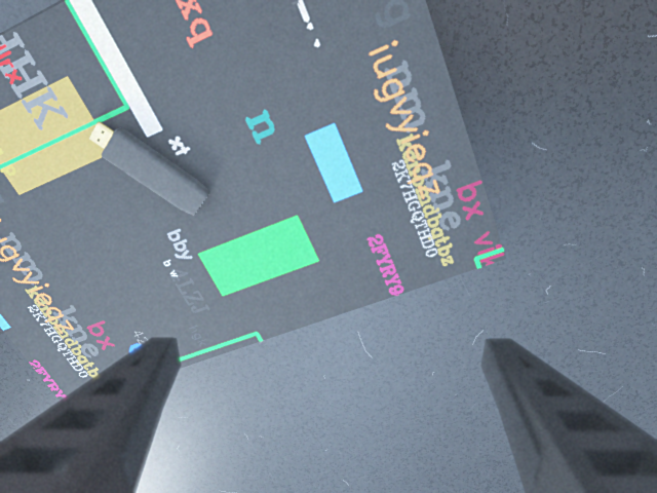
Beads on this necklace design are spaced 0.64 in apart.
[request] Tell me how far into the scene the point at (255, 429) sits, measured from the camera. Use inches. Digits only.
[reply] 10.5
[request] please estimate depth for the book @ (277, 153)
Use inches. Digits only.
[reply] 7.5
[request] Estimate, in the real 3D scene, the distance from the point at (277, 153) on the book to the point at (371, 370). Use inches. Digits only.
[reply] 4.7
